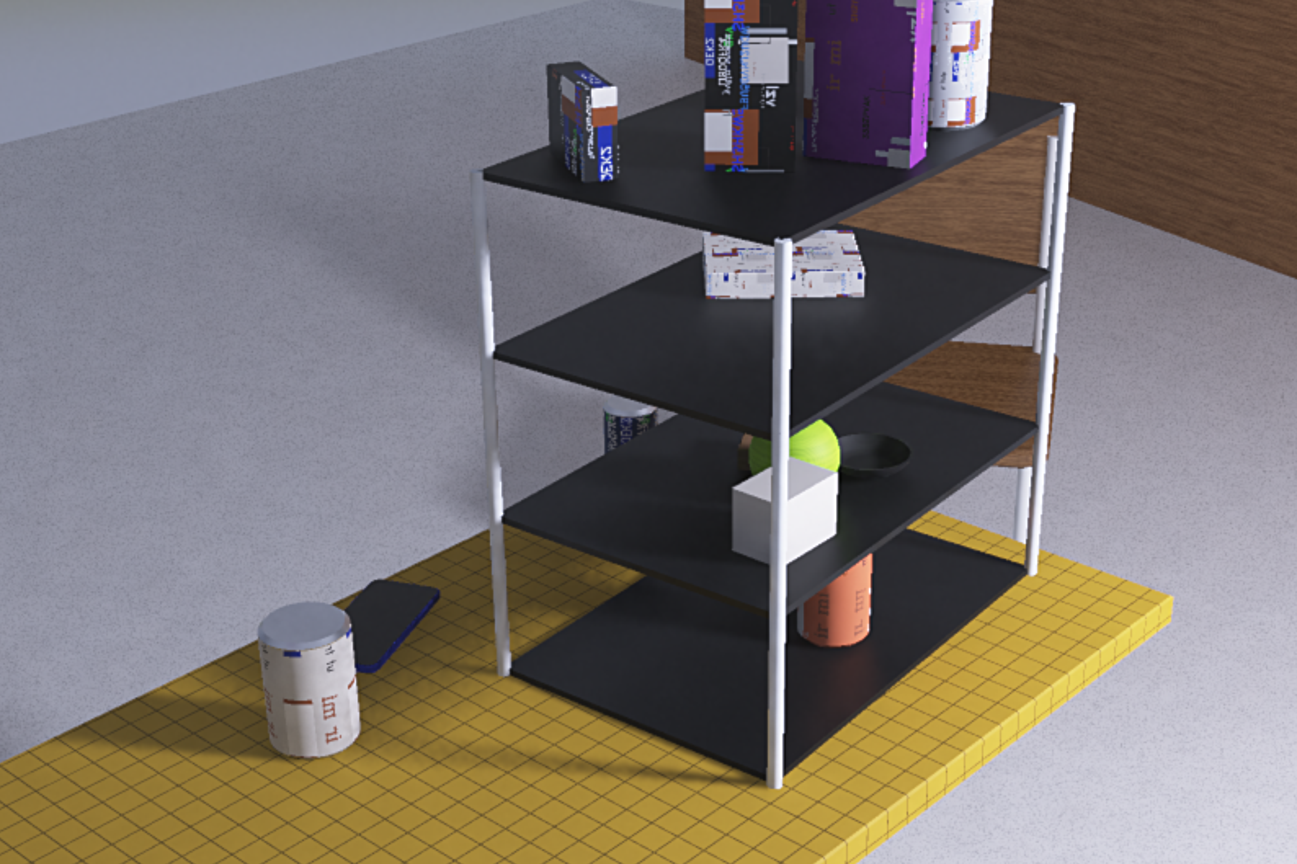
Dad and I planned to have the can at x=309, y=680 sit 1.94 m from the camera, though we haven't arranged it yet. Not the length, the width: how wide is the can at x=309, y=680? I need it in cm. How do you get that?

Depth ≈ 155.5 cm
Edges: (264, 685), (355, 676)
Span in the image = √((355 − 264)² + (685 − 676)²) = 91 px
Focal length ≈ 1940 px
Physical span = depth × span in the image / focal length = 155.5 × 91 / 1940 = 7.3 cm
